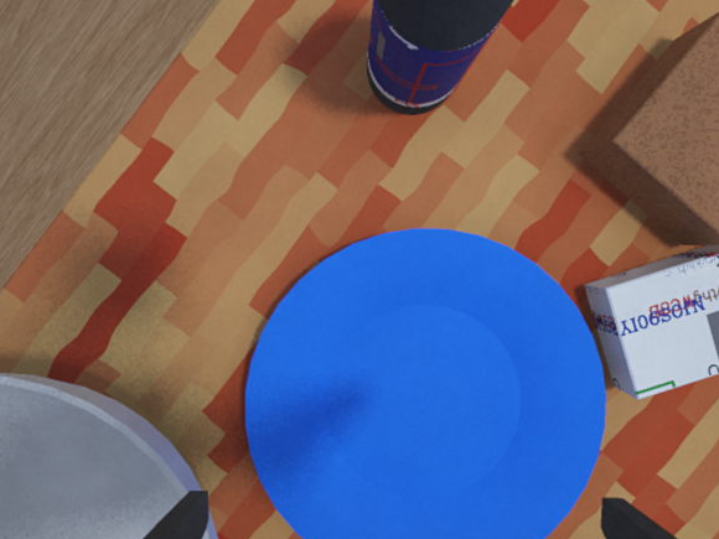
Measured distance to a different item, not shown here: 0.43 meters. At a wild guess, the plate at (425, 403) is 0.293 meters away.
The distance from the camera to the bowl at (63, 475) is 0.252 meters.
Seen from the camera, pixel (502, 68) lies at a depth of 0.249 meters.
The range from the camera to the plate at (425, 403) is 0.253 meters.
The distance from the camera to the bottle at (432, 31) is 0.152 meters.
